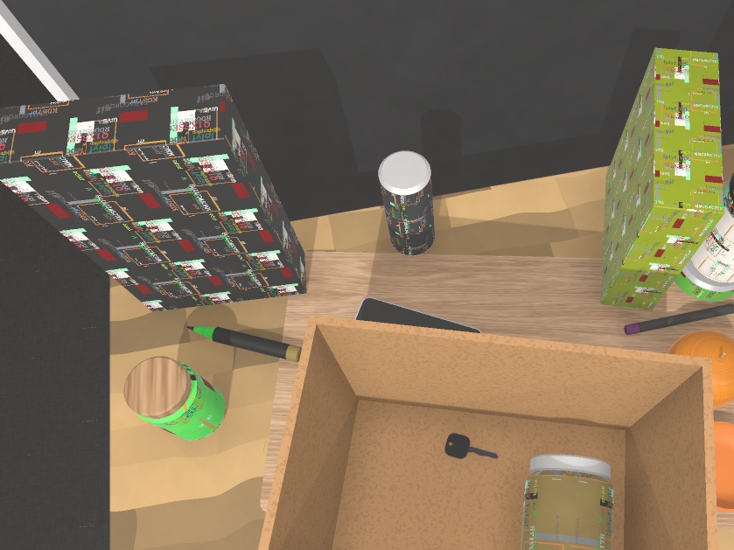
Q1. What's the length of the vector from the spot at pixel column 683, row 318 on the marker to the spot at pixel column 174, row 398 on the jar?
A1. 53.3 cm

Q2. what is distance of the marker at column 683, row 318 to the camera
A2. 68.8 cm

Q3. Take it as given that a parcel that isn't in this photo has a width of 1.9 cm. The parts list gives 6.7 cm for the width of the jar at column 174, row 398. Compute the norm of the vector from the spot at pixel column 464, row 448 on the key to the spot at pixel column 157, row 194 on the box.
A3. 40.8 cm

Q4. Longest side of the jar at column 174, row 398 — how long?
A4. 11.6 cm

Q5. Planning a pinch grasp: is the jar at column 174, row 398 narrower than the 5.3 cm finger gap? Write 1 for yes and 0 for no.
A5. 0

